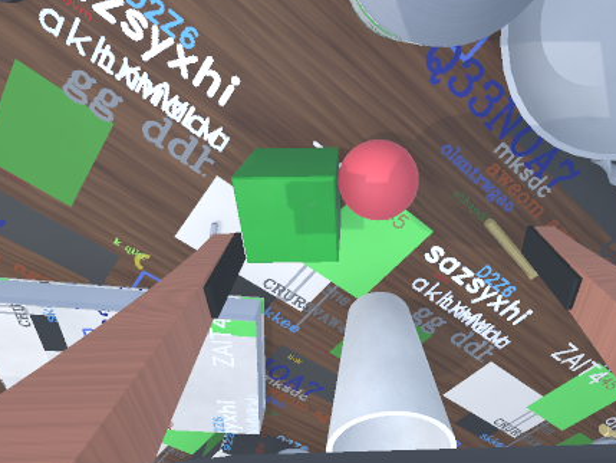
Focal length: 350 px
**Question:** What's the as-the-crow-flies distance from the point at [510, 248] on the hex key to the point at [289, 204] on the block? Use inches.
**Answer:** 5.8

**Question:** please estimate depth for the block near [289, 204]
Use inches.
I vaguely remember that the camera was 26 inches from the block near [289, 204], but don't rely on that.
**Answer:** 6.6

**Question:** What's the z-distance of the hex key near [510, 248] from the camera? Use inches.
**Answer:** 8.3

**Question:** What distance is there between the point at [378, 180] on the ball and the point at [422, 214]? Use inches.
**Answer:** 2.6

